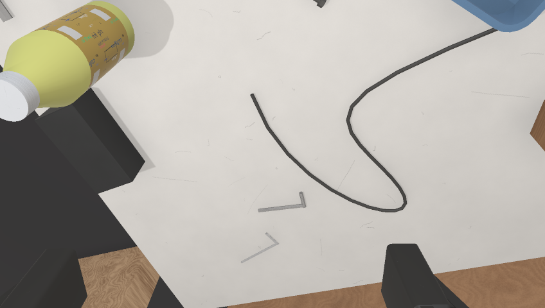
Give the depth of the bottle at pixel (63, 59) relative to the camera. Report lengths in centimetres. 28
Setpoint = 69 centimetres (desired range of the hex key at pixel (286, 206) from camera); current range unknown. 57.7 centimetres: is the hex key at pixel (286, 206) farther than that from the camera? no
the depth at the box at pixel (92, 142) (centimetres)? 40.3
